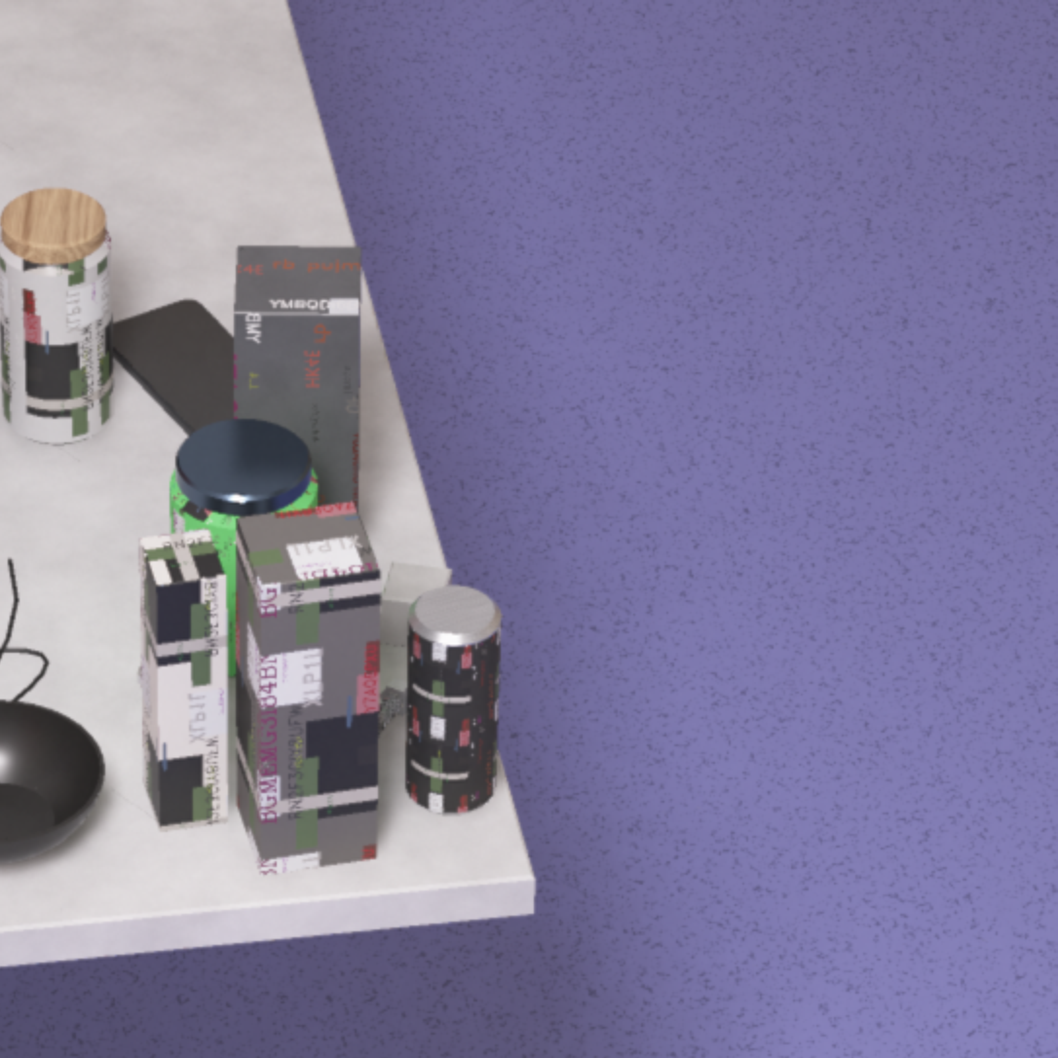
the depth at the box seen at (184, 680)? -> Approximately 3.47 m
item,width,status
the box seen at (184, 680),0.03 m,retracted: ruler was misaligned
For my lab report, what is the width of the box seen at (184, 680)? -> Approximately 0.05 m
